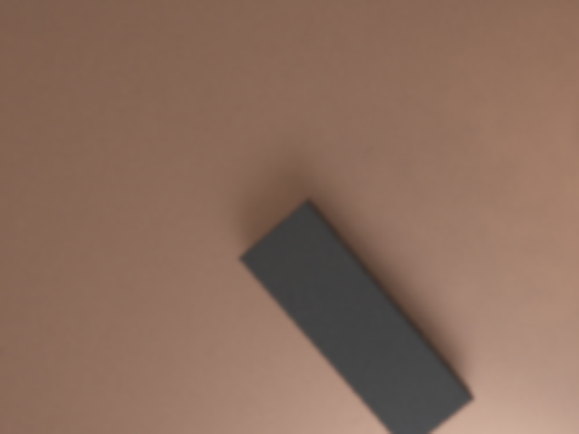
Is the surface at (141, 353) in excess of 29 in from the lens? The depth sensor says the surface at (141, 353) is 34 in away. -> Yes
